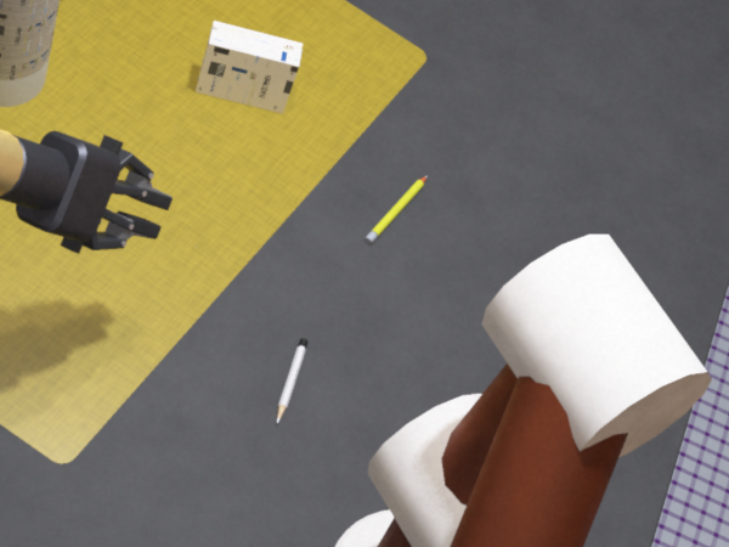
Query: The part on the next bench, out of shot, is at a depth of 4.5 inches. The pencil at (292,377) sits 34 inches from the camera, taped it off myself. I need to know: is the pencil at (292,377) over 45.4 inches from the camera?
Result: nope
